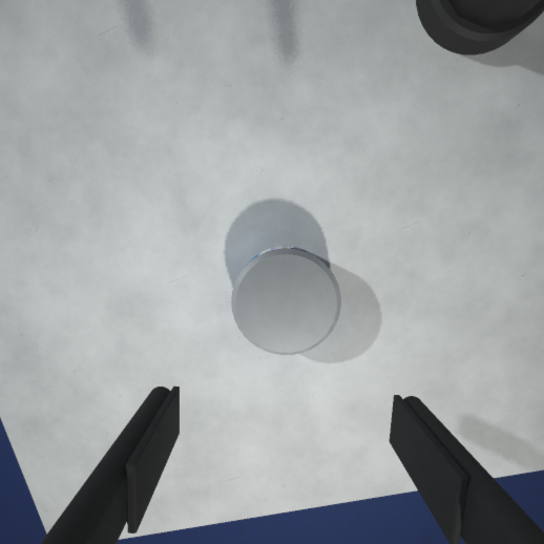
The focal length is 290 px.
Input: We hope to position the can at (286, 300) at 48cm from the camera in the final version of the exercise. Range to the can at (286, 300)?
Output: about 22cm
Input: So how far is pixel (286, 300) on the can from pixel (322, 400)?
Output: about 12cm
